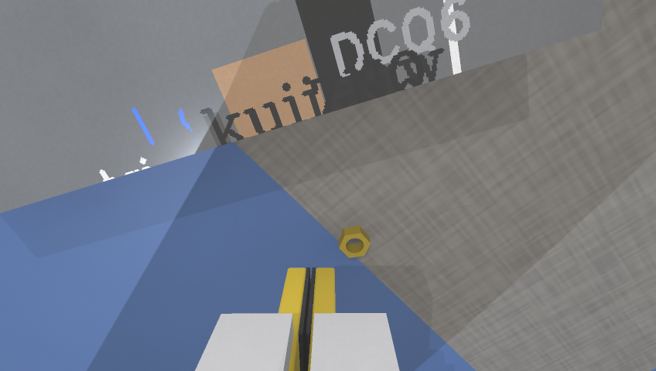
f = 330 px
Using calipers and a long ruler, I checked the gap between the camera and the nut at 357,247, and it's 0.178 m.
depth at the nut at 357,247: 0.178 m.
